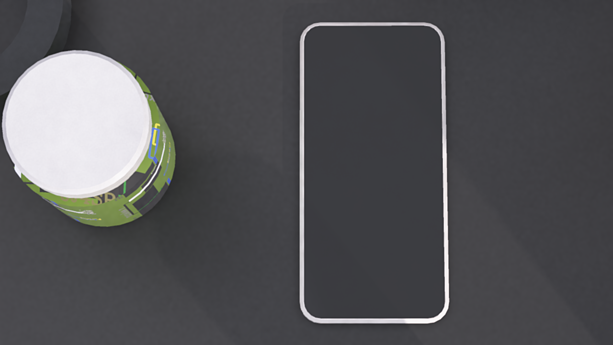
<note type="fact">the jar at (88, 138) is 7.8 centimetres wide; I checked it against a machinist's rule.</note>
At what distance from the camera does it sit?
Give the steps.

Physical size ≈ 7.8 cm (given)
Endpoints: (19, 175), (156, 104)
Apparent size = √((156 - 19)² + (175 - 104)²) = 154 px
Focal length ≈ 1380 px
Distance = focal length × physical size / apparent size = 1380 × 7.8 / 154 = 69.9 cm
